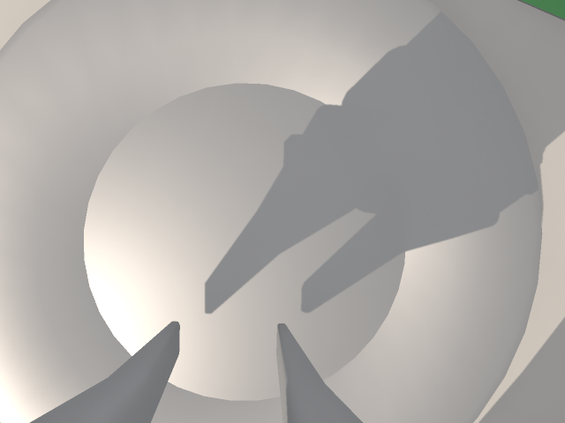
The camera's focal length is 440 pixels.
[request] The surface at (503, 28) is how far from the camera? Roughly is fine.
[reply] 19 centimeters
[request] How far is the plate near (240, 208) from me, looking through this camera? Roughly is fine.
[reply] 18 centimeters
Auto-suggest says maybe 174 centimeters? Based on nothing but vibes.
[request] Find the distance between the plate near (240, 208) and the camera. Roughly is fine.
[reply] 18 centimeters
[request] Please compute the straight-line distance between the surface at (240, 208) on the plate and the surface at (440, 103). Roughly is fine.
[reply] 9 centimeters
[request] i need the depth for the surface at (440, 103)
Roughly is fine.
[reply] 18 centimeters
